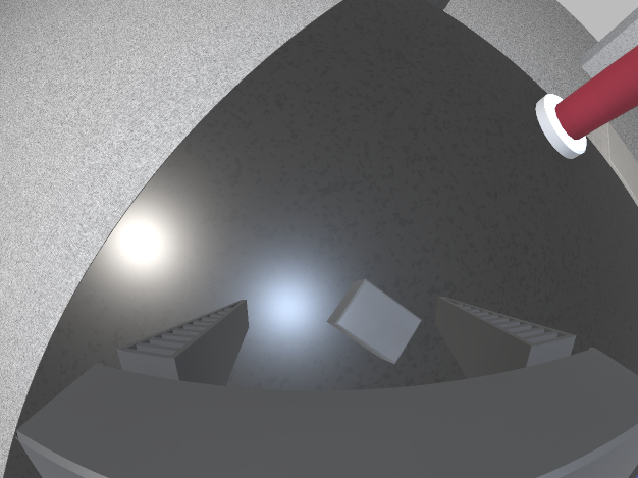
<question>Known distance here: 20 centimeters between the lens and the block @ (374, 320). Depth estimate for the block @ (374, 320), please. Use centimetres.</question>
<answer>20</answer>
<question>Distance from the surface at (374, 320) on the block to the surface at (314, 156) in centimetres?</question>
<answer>14.3</answer>
